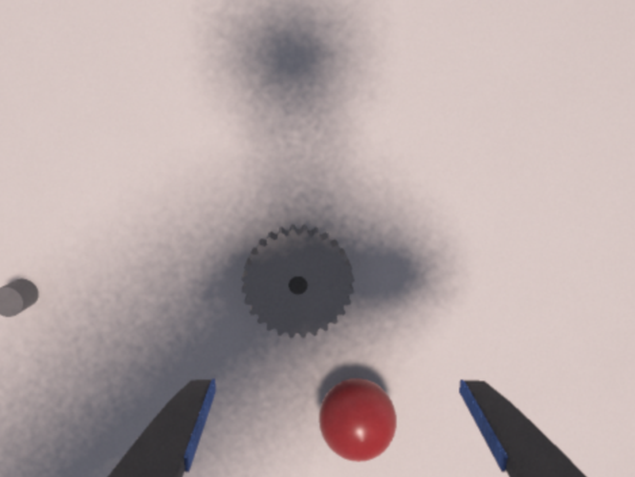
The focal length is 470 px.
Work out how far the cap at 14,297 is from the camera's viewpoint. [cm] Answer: 22.4 centimeters
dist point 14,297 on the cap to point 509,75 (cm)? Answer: 26.4 centimeters
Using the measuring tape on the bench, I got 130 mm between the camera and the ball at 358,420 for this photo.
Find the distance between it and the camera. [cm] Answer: 13 centimeters
